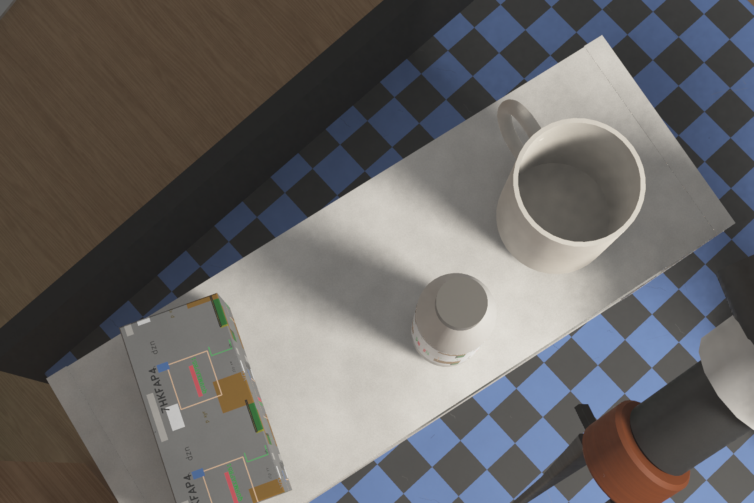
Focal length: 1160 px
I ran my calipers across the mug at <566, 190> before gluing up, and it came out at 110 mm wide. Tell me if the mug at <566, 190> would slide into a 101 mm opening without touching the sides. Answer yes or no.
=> no
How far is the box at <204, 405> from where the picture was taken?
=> 908 mm
